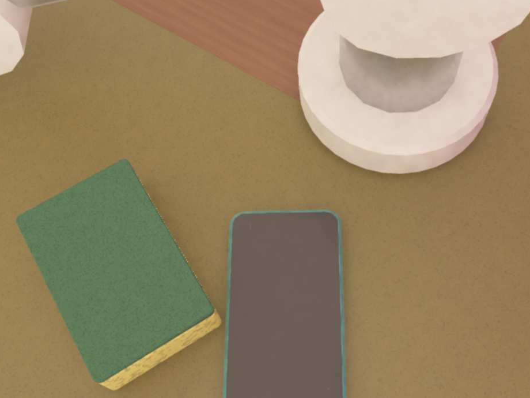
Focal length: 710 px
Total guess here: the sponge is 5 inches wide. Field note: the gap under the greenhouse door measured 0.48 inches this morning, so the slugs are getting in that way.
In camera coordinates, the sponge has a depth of 16 inches.
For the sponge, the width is 3 inches.
